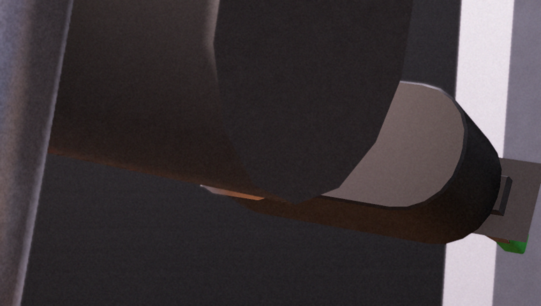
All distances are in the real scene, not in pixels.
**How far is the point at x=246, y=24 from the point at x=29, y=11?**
~5.6 cm

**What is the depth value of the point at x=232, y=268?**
~324.7 cm

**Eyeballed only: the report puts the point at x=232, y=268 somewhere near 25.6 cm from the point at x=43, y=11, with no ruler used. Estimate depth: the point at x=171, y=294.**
~324.3 cm

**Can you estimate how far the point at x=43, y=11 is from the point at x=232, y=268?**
~292.9 cm

